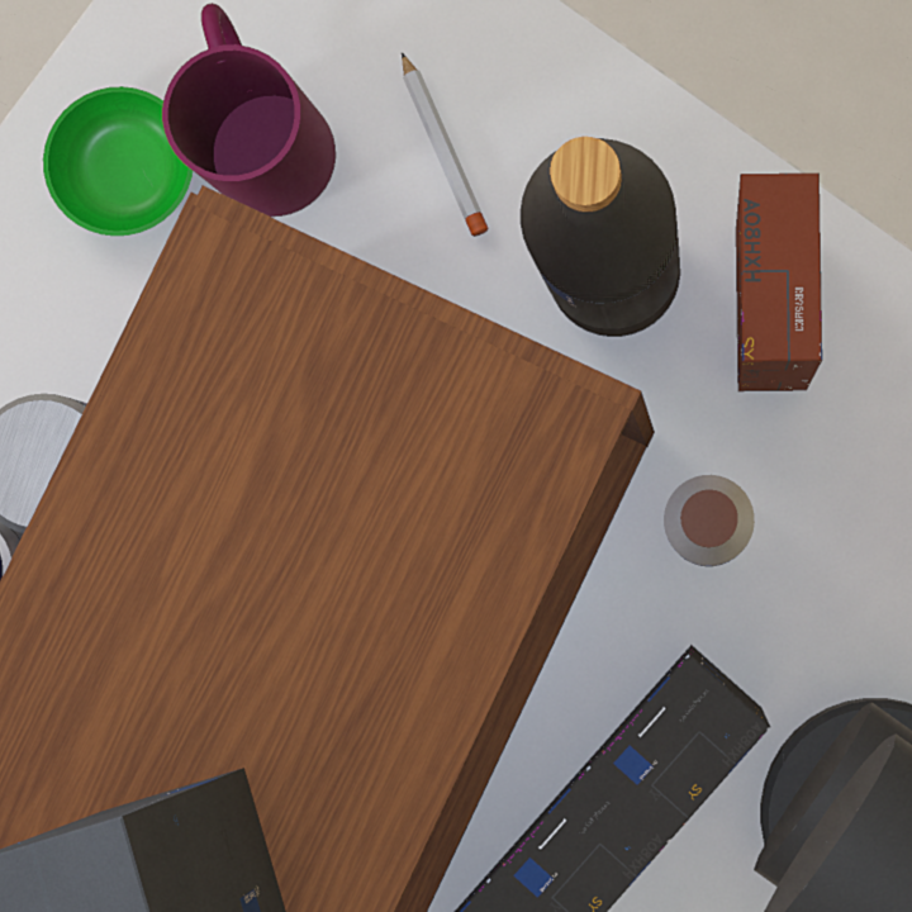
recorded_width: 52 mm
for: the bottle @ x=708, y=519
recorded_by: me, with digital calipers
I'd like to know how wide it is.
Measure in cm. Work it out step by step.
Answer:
Physical span = 5.2 cm (from the question)
So the width is 5.2 cm.
